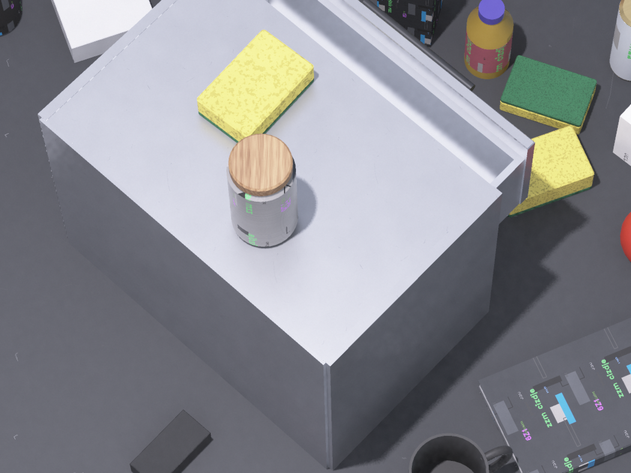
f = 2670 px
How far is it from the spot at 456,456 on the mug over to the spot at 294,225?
0.38 m
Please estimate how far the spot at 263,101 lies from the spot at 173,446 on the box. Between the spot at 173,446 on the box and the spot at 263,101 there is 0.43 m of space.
0.43 m
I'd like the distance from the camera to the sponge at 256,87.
2.77 m
